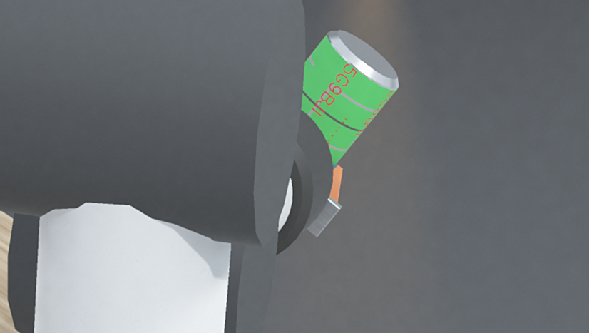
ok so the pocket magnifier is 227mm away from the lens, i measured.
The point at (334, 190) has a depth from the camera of 888mm.
